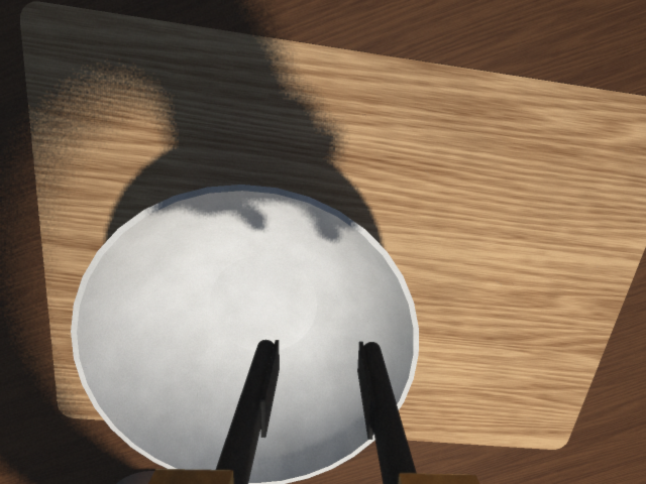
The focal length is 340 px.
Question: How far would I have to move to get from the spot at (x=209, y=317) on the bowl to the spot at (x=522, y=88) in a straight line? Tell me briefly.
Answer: Straight line: 26.3 cm.

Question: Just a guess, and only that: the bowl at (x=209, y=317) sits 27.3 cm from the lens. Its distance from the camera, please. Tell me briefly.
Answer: Roughly 24.9 cm from the viewpoint.

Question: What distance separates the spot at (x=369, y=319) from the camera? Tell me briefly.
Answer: 23.1 cm or so.

